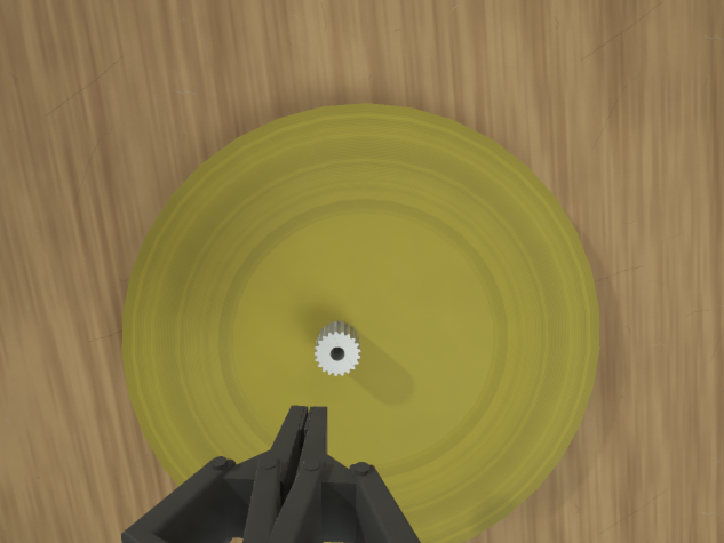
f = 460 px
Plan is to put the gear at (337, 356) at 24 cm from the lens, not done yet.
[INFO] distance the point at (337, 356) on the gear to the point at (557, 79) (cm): 18.5
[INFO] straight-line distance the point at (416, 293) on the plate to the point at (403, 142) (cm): 8
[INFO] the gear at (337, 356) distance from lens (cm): 23.6
